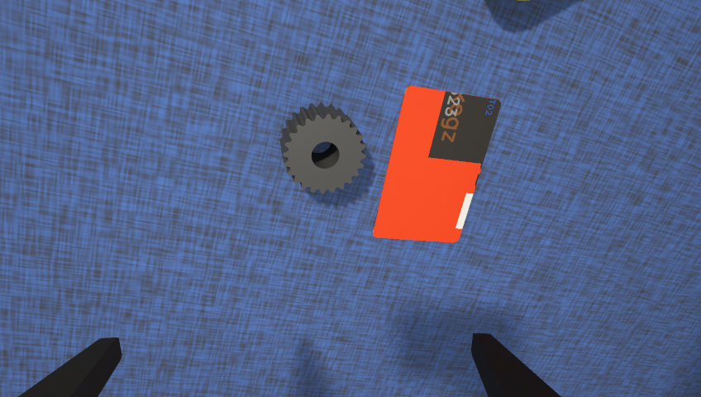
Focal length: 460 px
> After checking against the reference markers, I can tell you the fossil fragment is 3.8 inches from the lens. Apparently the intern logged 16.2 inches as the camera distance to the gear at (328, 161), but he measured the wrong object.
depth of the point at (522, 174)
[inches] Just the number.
10.4
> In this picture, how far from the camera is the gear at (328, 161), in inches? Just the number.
8.6
